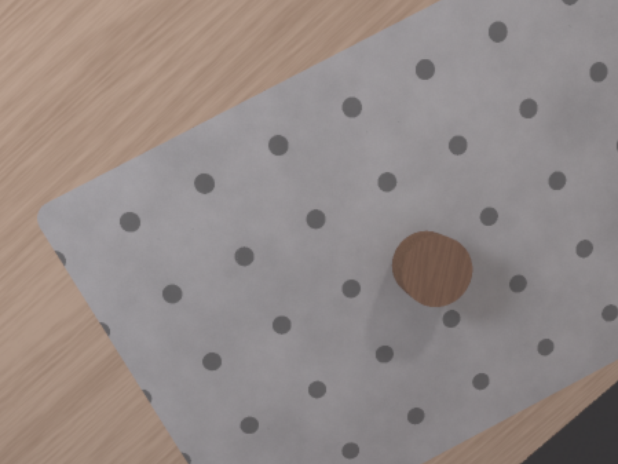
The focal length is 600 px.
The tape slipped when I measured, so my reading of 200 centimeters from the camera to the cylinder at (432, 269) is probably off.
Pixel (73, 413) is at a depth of 42 centimeters.
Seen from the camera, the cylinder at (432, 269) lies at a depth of 40.1 centimeters.
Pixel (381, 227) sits 42.6 centimeters from the camera.
